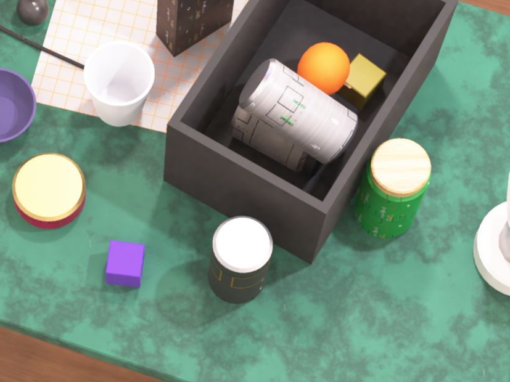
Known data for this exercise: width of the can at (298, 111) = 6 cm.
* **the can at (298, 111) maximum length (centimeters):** 12
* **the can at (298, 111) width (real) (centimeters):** 6
